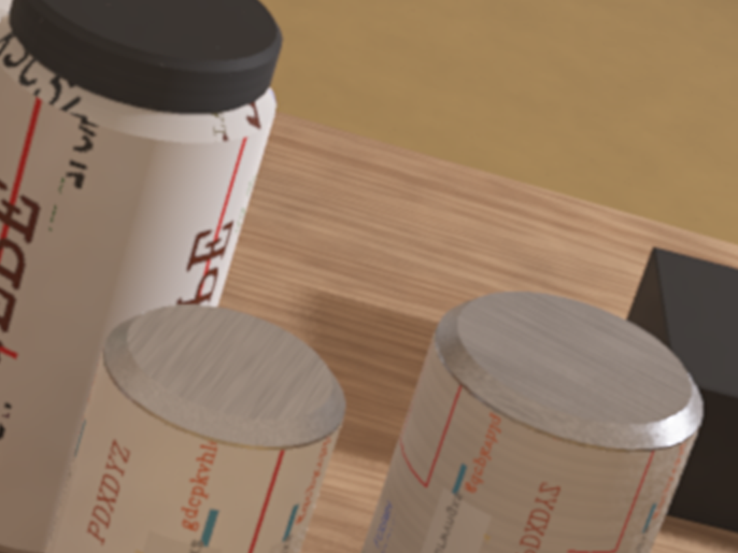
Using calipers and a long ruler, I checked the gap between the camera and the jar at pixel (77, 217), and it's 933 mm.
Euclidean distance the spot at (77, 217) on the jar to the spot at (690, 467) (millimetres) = 286
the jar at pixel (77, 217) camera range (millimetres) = 933
